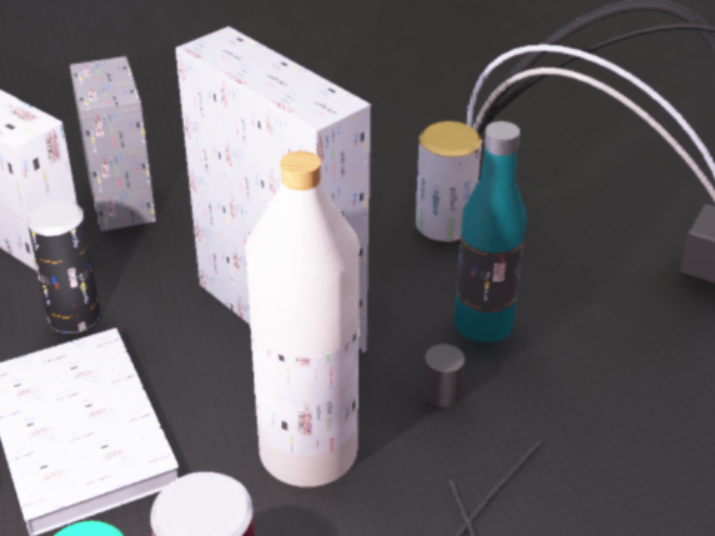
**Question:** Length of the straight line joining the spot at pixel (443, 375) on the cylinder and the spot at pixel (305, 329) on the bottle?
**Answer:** 20.9 cm.

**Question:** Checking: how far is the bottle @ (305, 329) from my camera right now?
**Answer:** 85.2 cm.

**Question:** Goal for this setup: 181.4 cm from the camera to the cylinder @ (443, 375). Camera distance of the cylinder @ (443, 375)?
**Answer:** 101.1 cm.

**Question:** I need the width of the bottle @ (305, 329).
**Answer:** 8.4 cm.

